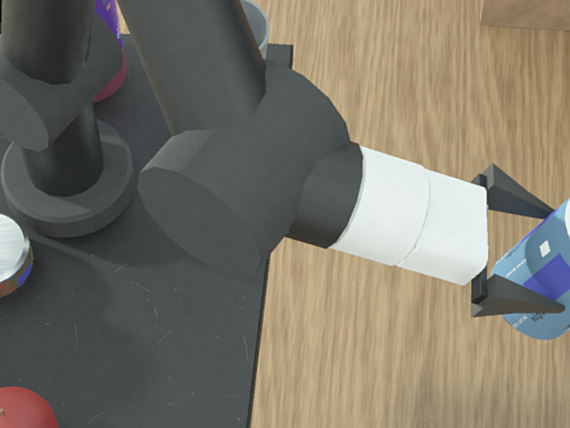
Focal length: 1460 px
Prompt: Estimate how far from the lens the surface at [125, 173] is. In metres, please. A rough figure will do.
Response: 1.5

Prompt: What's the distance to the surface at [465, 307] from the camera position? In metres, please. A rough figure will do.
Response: 2.2

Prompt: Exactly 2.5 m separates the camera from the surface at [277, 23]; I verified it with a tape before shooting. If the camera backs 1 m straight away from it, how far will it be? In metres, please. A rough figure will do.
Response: 3.5

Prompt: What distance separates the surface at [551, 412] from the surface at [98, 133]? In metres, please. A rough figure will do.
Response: 0.9

